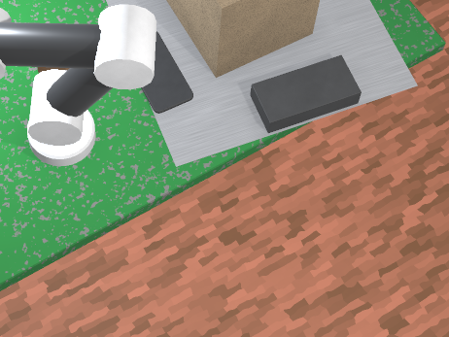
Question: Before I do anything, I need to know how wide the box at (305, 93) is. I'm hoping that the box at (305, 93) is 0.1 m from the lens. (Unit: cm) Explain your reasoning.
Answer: Depth ≈ 194.1 cm
Endpoints: (297, 69), (313, 118)
Size in pixels = √((313 - 297)² + (118 - 69)²) = 52 px
Focal length ≈ 1120 px
Actual size = depth × size in pixels / focal length = 194.1 × 52 / 1120 = 9.0 cm
